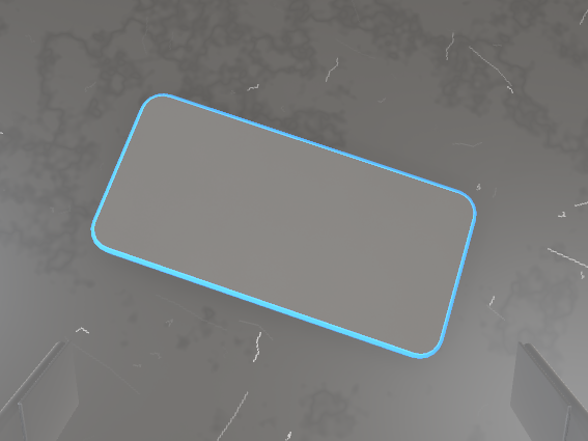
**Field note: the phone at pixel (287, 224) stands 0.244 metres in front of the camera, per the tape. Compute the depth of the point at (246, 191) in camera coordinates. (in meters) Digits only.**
0.246

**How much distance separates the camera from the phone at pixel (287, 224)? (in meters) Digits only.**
0.244

